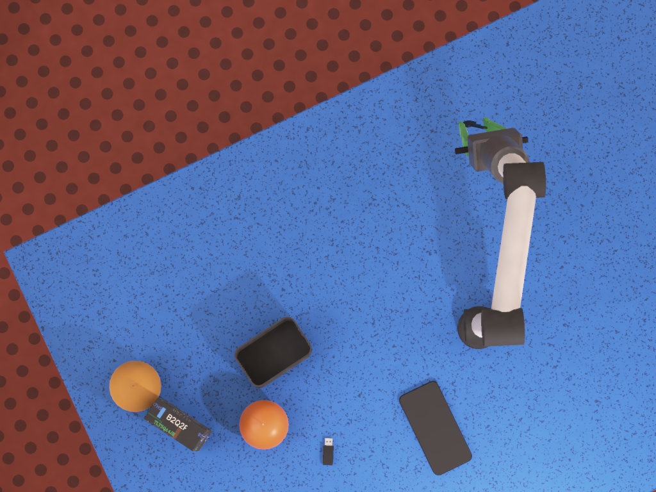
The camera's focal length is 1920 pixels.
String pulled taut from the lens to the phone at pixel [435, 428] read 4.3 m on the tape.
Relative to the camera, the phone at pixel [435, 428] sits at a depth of 4.3 m.
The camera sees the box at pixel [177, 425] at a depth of 4.1 m.
